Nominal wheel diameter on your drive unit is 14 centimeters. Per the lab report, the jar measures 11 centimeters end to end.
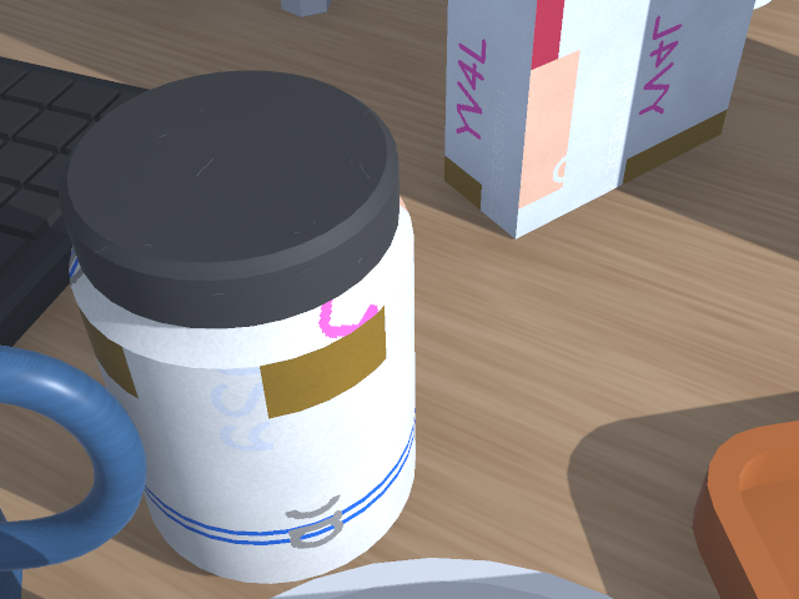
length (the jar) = 11 centimeters.
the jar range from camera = 16 centimeters.
